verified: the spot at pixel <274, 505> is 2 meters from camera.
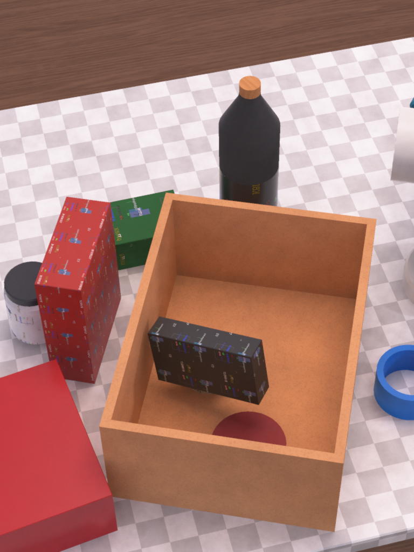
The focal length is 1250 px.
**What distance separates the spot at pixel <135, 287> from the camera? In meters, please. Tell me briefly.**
2.36 meters from the camera.

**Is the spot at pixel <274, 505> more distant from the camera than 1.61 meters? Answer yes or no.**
yes

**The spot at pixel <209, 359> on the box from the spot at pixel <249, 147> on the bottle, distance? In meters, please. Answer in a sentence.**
It comes to 0.39 meters.

